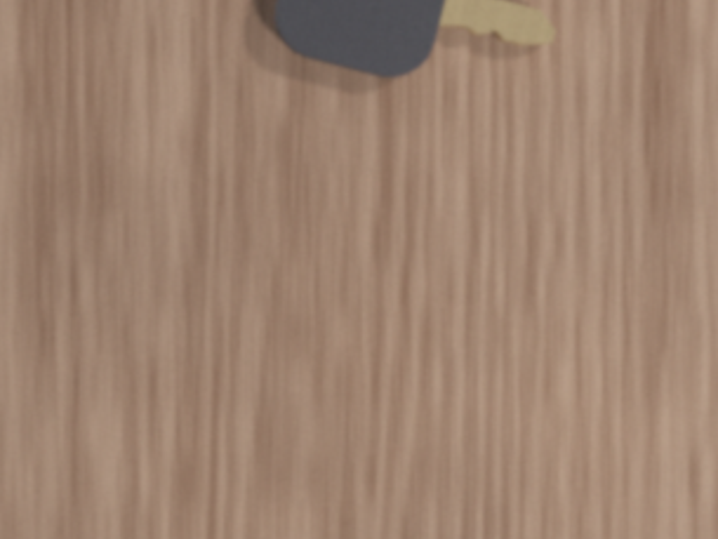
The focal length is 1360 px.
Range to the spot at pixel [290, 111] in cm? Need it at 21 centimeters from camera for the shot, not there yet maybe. 22 centimeters.
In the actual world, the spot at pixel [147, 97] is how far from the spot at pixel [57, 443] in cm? 6 centimeters.
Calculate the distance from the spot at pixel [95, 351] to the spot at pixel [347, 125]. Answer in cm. 5 centimeters.
